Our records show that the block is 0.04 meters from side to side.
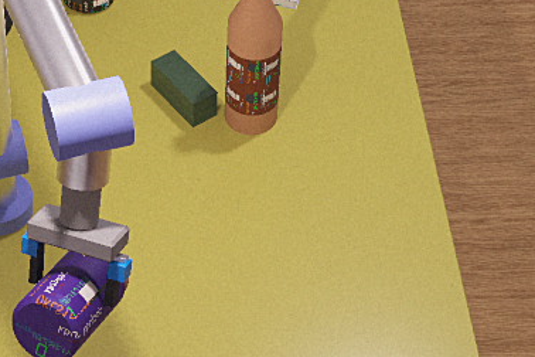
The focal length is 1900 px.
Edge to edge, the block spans 0.04 meters.
